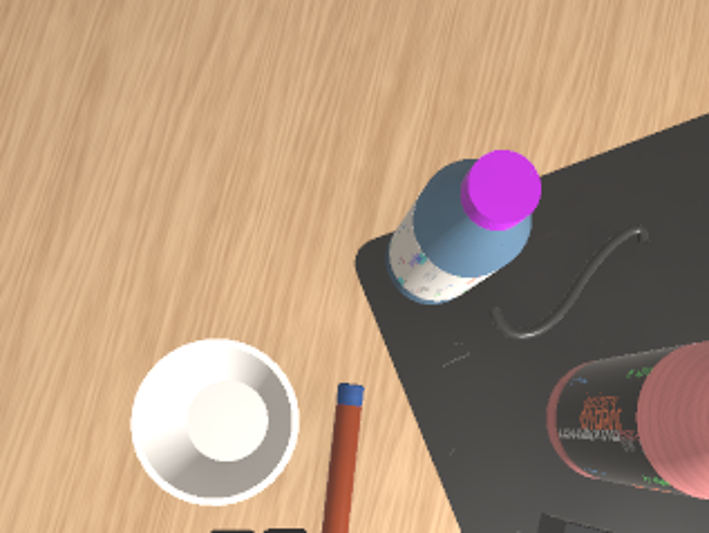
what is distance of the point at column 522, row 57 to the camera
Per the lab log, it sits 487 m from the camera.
487 m can't be right. It looks like about 487 mm.
